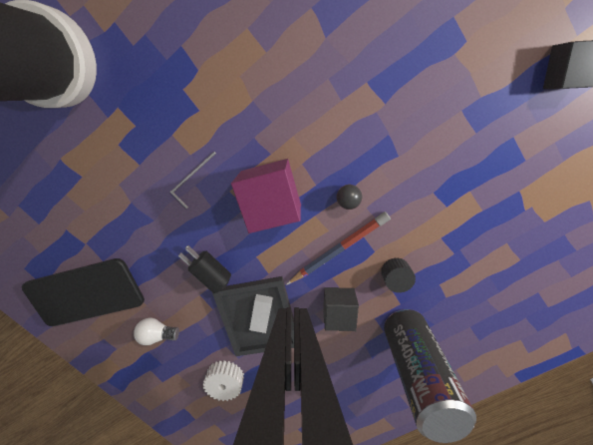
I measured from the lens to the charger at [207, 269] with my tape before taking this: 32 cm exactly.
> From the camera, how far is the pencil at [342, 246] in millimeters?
324
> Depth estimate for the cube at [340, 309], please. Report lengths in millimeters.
325
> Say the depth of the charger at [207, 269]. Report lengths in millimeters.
320
